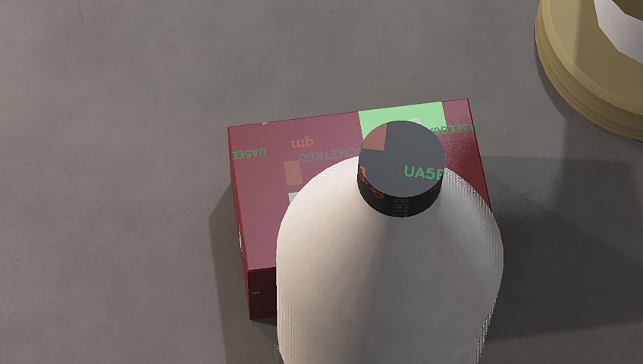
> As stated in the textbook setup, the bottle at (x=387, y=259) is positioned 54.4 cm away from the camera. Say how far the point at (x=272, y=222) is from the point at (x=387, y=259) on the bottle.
21.8 cm.
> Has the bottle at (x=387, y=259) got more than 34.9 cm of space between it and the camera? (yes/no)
Yes.
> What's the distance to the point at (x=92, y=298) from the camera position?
80.1 cm.
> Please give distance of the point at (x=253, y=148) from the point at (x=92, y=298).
10.7 cm.
